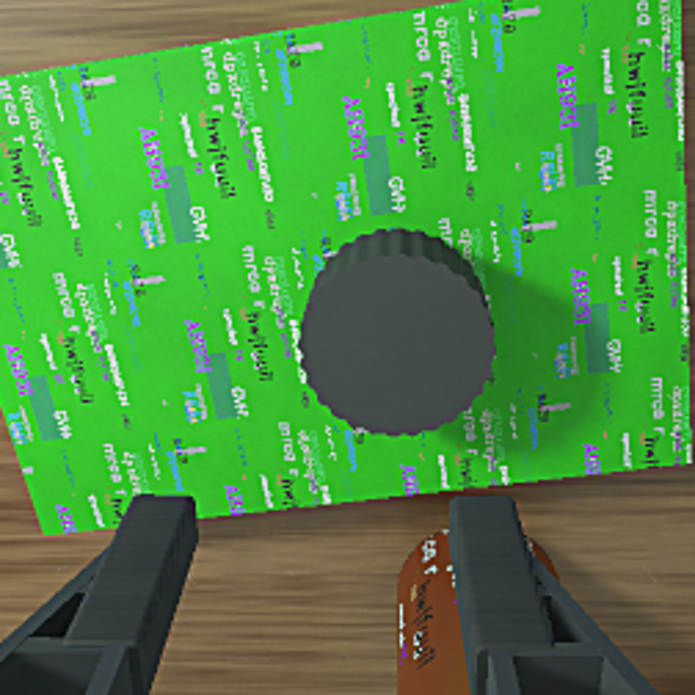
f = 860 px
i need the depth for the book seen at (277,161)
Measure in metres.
0.268 m
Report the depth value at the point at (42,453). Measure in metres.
0.313 m
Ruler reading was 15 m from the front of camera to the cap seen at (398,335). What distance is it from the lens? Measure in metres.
About 0.255 m, going by the photo. Is 15 m a typo?
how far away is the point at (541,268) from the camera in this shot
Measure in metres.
0.277 m
